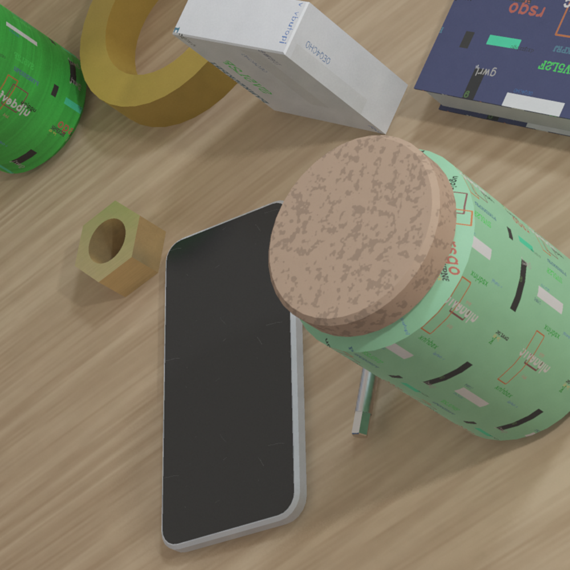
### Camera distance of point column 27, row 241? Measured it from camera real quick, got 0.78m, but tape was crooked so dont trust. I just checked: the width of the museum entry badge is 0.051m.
roughly 0.947m

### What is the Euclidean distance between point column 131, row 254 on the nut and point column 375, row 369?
roughly 0.239m

